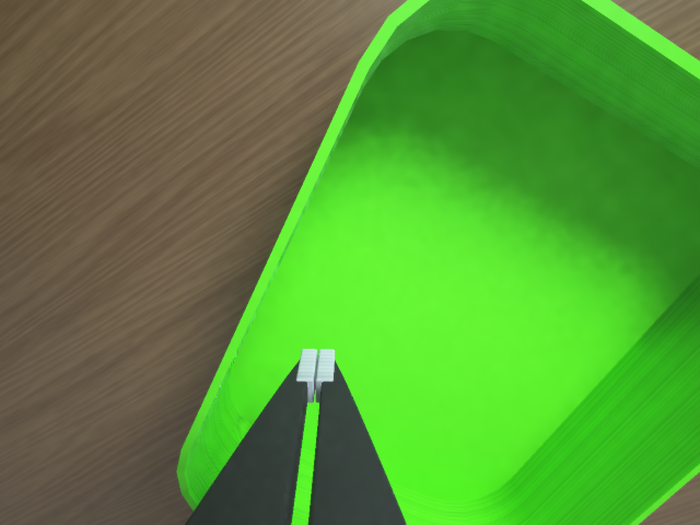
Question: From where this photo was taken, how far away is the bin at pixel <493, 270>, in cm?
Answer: 22.5cm

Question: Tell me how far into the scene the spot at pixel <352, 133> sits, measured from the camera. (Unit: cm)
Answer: 19.8cm

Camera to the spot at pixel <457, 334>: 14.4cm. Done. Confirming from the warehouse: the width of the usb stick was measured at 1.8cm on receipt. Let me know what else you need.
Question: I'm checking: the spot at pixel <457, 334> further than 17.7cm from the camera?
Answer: nope

